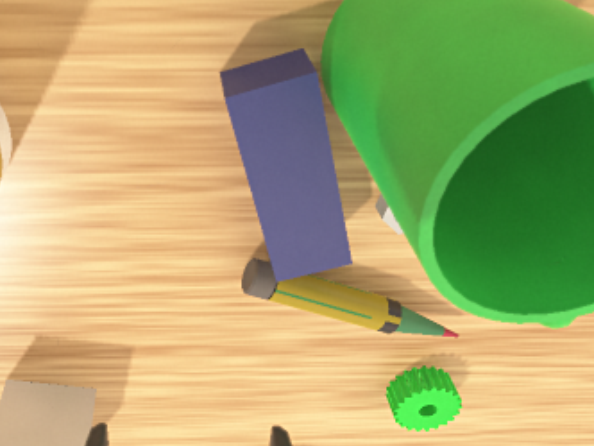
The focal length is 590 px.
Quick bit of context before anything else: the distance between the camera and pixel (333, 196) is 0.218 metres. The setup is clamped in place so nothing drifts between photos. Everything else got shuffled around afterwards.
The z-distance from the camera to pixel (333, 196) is 0.218 metres.
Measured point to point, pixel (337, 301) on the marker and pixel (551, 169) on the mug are 0.104 metres apart.
